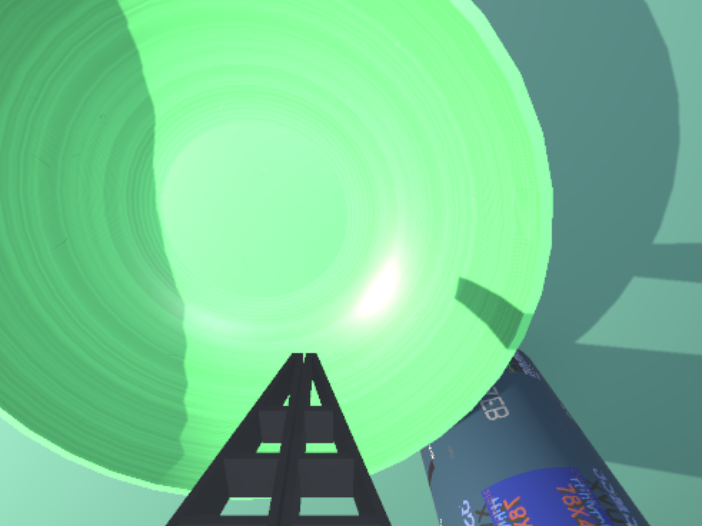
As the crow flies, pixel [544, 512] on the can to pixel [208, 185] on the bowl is 157 mm.
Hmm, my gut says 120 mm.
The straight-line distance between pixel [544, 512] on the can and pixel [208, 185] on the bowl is 157 mm.
